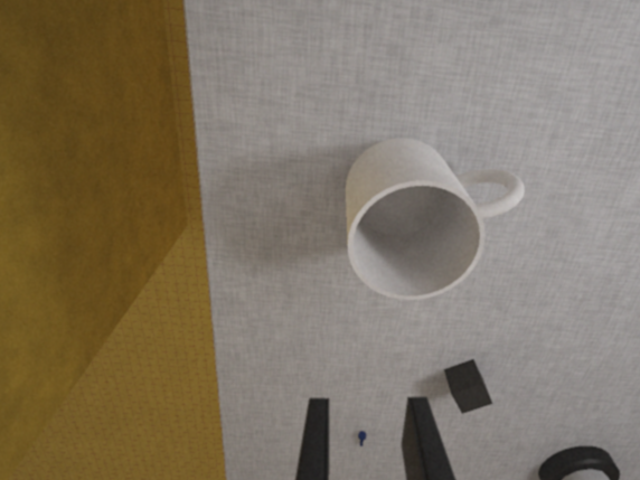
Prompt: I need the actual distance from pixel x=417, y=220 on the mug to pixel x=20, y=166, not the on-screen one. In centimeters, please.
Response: 59

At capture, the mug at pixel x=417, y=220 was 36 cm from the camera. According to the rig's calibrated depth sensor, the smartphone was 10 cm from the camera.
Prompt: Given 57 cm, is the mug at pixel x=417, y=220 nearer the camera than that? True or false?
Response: true

